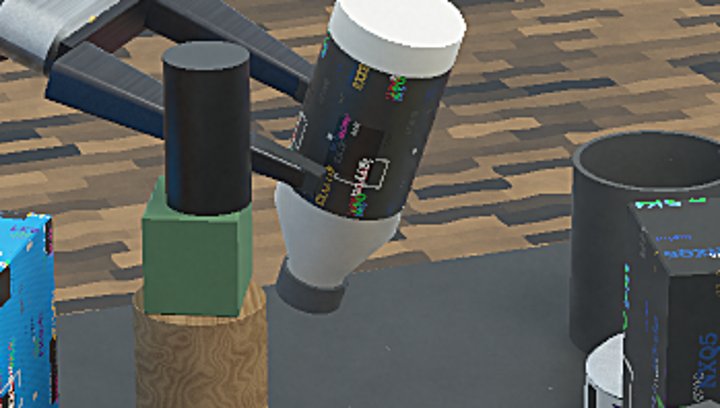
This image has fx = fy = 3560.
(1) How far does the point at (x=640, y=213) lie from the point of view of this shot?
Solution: It's about 1.31 meters away.
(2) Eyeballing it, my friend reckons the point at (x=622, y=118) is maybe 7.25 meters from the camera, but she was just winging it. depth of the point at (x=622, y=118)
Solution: Somewhere near 3.99 meters.
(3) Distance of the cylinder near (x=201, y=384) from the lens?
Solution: 1.4 meters.
